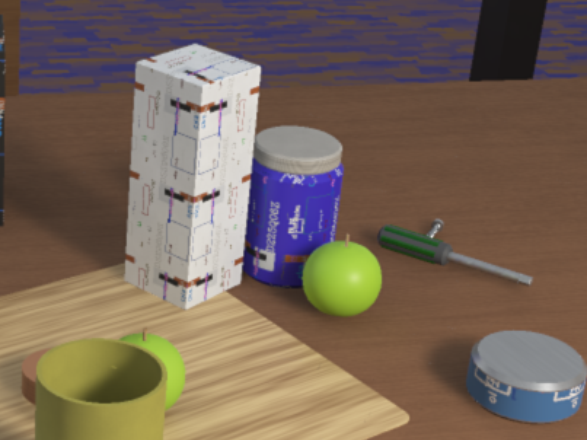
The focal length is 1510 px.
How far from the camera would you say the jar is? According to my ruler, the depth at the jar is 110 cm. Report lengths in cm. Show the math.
Distance from the camera ≈ 110.0 cm (your figure)
No estimate is needed, so the answer is 110.0 cm.
